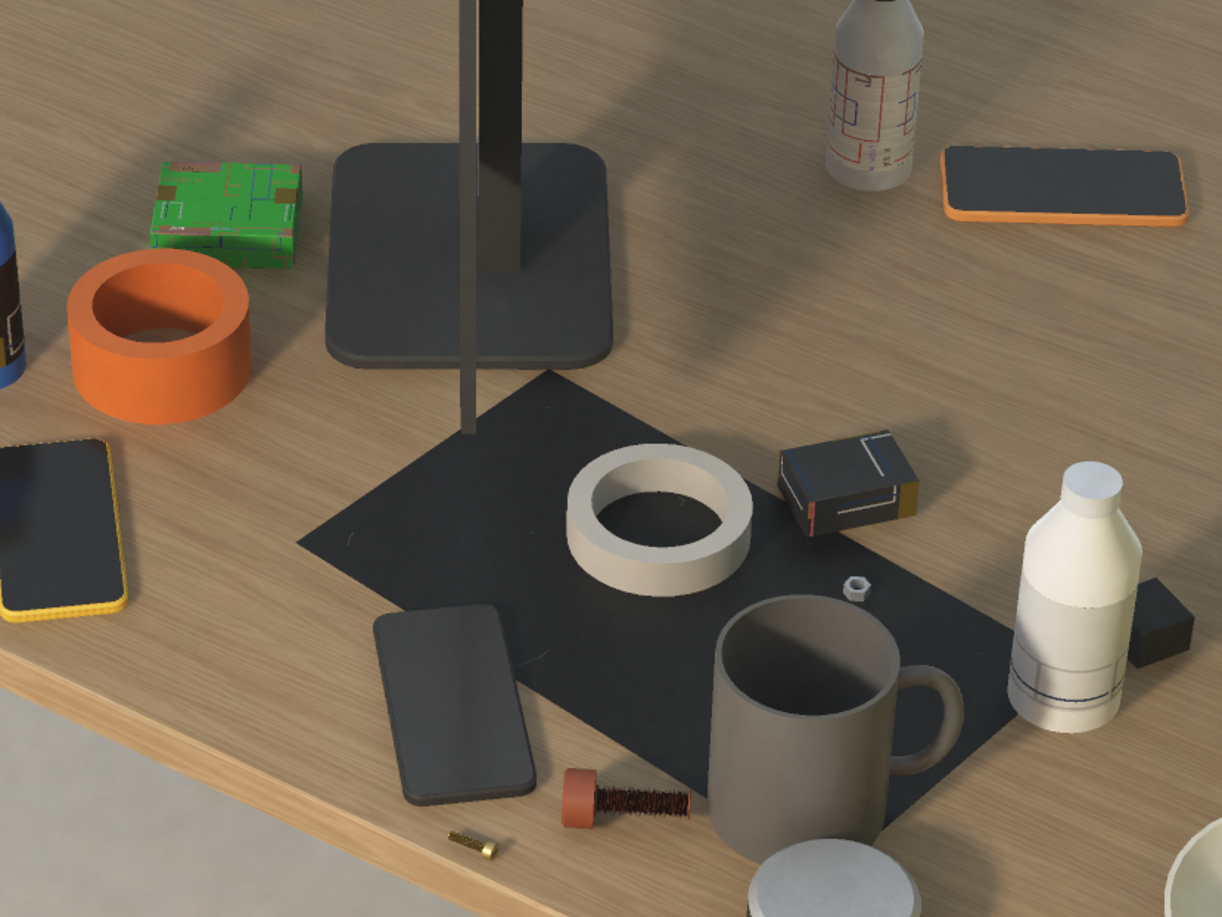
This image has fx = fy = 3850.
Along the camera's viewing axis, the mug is 189 centimetres out.
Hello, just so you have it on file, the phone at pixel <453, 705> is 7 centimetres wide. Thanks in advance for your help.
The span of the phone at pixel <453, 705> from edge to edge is 7 centimetres.
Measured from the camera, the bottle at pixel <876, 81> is 238 centimetres away.
